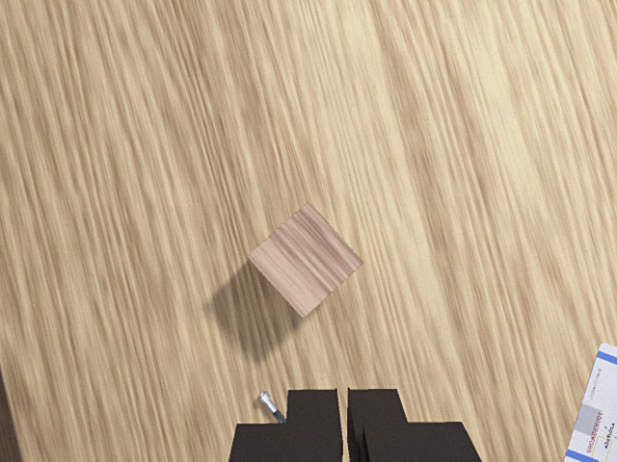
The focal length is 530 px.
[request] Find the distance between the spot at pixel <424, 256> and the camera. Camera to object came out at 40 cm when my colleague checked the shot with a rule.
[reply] 40 cm
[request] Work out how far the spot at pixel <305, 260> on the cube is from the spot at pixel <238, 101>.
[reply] approximately 14 cm
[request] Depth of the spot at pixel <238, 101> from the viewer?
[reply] approximately 39.9 cm
